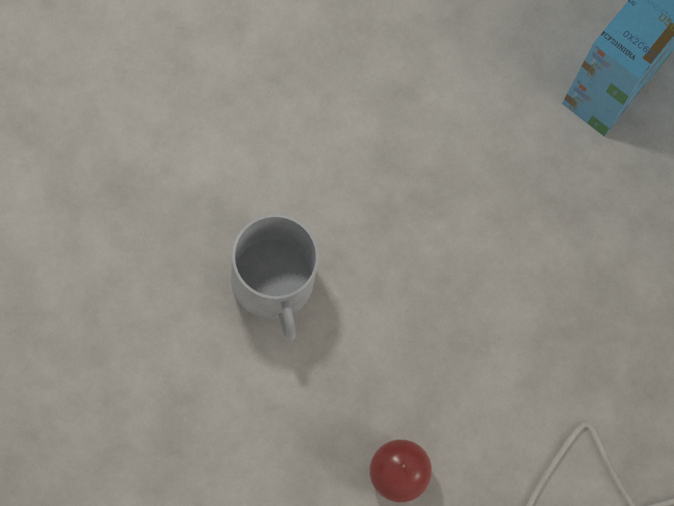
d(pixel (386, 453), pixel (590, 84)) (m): 0.5
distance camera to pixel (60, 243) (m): 2.7
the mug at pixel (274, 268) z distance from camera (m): 2.7
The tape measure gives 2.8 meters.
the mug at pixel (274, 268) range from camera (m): 2.8
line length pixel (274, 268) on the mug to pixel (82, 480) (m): 0.3
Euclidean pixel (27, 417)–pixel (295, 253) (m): 0.4
